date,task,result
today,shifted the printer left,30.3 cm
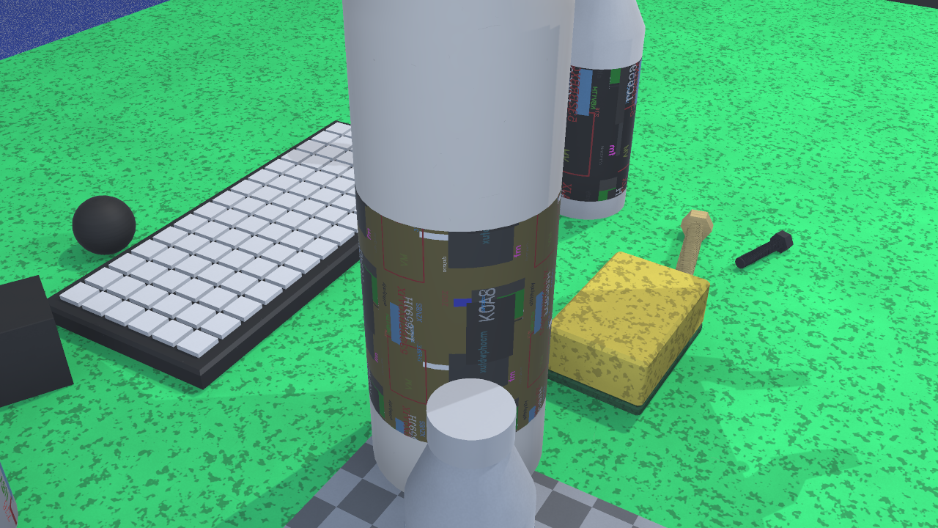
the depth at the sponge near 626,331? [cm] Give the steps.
Real size ≈ 7.4 cm
Edge pixels: (567, 304), (684, 353)
Apparent size = √((684 - 567)² + (353 - 304)²) = 127 px
Focal length ≈ 920 px
Distance = focal length · real size / apparent size = 920 · 7.4 / 127 = 53.6 cm
